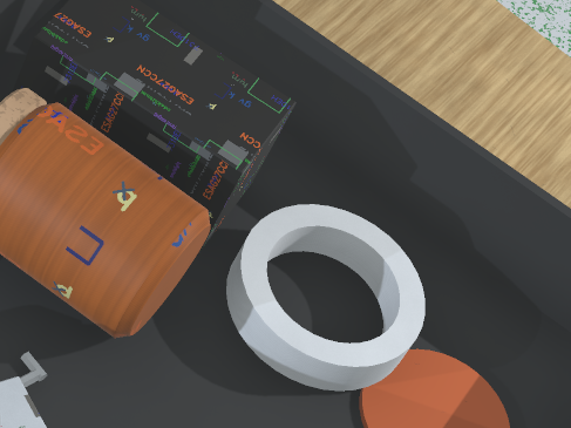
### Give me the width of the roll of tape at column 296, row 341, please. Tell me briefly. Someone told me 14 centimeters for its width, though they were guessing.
10.3 centimeters, roughly.

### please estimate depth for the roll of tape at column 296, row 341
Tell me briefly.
About 117 centimeters from the camera.

